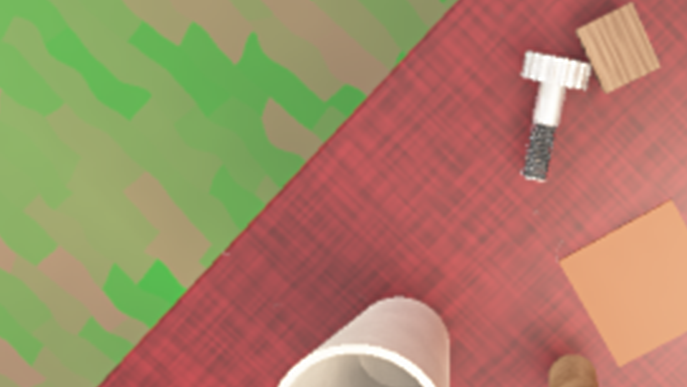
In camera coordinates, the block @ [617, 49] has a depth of 37 cm.
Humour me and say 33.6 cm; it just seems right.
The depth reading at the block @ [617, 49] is 37 cm.
